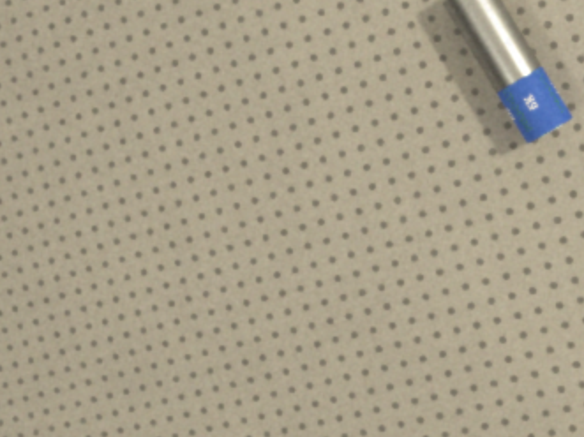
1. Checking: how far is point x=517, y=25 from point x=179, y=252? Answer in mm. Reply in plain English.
My estimate is 186 mm.
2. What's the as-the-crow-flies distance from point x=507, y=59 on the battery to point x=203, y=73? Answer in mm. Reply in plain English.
Looks like 138 mm.
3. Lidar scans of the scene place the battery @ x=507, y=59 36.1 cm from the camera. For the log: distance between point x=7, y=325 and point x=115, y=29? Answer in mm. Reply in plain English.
It comes to 159 mm.
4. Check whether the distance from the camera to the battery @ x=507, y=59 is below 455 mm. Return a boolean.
True
